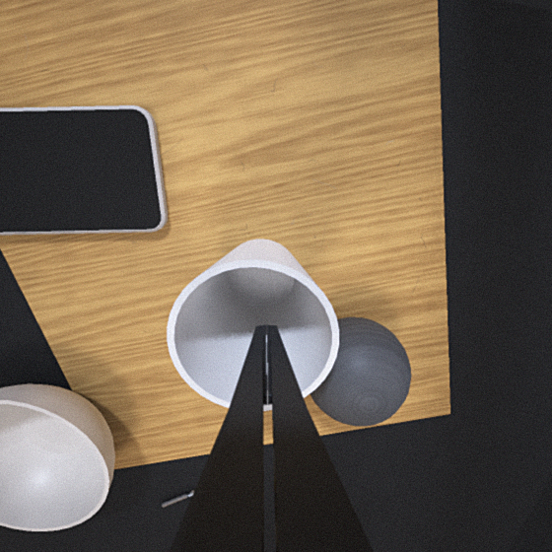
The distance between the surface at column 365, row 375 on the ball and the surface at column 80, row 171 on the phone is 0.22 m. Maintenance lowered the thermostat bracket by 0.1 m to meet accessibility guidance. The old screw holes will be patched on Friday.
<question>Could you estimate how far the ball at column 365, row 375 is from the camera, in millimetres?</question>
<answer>Around 186 millimeters</answer>
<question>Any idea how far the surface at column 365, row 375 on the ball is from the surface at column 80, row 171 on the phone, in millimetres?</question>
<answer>220 millimeters</answer>
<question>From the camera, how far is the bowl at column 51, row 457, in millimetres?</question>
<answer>Around 285 millimeters</answer>
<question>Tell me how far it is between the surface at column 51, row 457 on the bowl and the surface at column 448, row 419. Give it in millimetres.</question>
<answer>Around 359 millimeters</answer>
